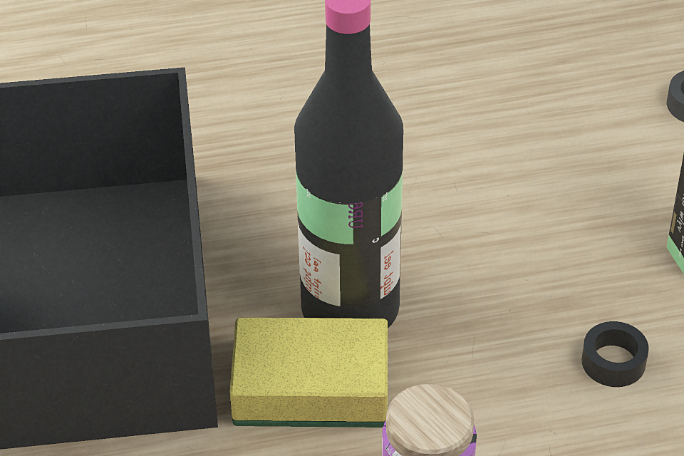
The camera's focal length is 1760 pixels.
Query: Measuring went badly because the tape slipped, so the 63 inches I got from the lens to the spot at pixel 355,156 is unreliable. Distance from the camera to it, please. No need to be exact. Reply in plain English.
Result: Estimated at 47 inches.
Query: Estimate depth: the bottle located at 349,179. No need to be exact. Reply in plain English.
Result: I'd say 48 inches.
